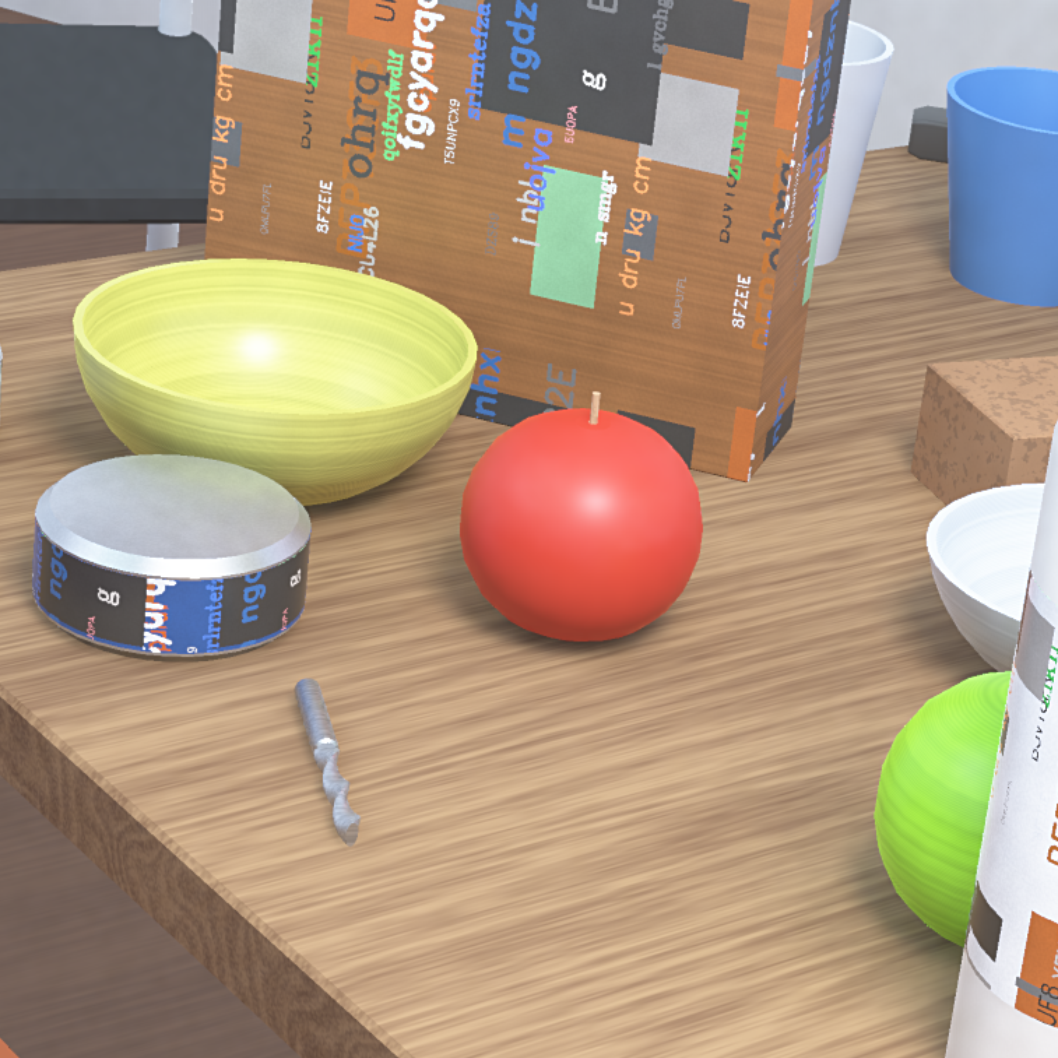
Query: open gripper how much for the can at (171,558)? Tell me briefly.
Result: Just about 83 mm.
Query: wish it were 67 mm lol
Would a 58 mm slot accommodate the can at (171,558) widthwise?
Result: no
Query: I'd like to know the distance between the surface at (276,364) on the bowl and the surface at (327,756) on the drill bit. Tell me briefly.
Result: Just about 265 mm.
